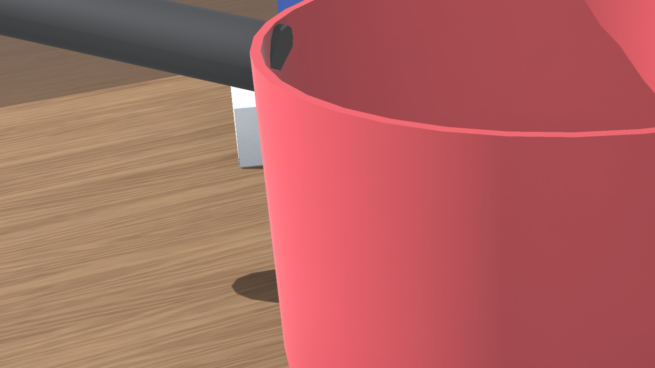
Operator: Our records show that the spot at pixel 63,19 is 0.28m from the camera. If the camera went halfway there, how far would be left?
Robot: Going by the figure you gave, it's 0.14m.
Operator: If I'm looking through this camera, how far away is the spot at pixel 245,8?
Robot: The spot at pixel 245,8 has a depth from the camera of 3.22m.
